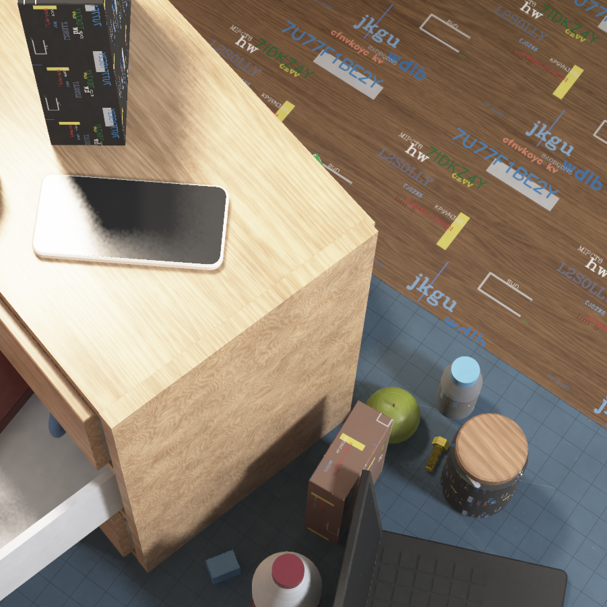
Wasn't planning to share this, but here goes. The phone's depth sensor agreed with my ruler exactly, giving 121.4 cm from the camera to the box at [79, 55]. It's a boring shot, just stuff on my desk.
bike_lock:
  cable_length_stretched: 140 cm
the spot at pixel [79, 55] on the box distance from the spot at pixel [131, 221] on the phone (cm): 15.4
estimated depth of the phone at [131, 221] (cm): 130.3
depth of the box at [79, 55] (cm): 121.4
